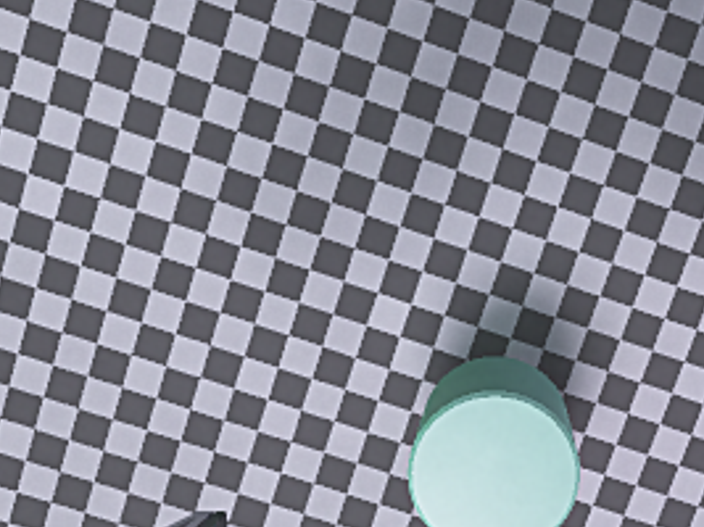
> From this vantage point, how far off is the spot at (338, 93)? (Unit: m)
Seen from the camera, the spot at (338, 93) lies at a depth of 0.207 m.
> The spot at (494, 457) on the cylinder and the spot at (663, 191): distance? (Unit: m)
From the spot at (494, 457) on the cylinder to the spot at (663, 191) it is 0.079 m.
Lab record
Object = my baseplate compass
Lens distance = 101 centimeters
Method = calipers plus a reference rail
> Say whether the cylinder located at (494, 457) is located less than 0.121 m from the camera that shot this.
No.
